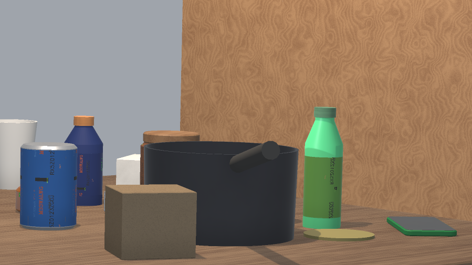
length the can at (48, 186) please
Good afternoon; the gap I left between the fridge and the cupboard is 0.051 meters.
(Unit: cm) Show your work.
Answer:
Distance from the camera ≈ 217.9 cm
Edges: (48, 142), (48, 230)
Size in the image = 230 - 142 = 88 px
Focal length ≈ 1680 px
True size = distance from the camera * size in the image / focal length = 217.9 * 88 / 1680 = 11.4 cm
